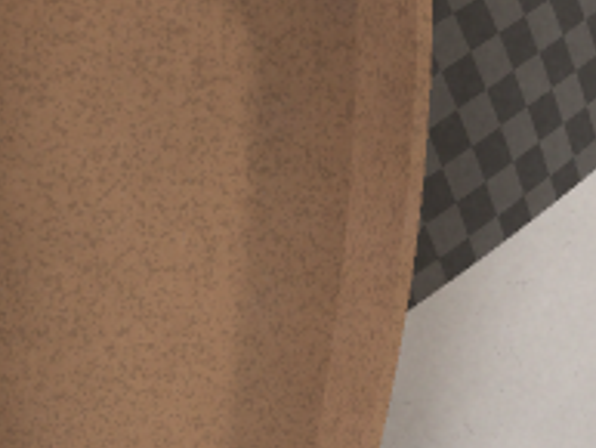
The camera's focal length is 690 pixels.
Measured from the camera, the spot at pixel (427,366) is 0.25 metres away.
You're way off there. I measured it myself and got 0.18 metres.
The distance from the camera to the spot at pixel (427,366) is 0.18 metres.
